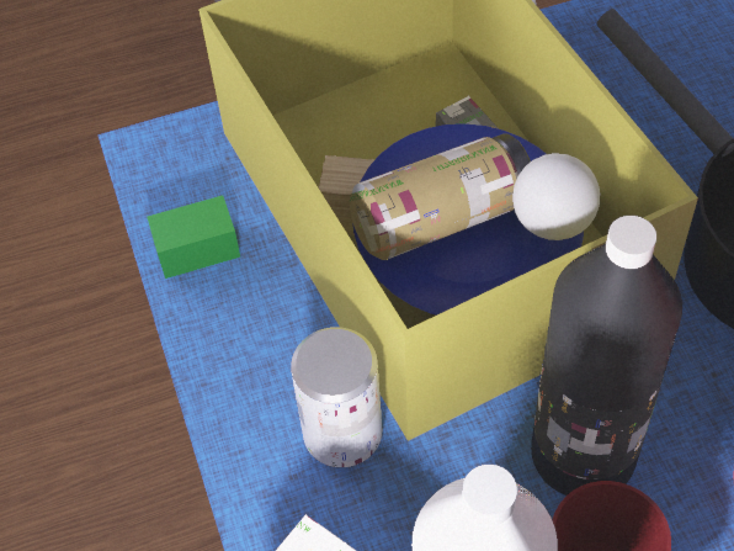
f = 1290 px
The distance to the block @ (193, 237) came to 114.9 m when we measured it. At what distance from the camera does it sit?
About 114.9 cm, going by the photo. Is 114.9 m a typo?
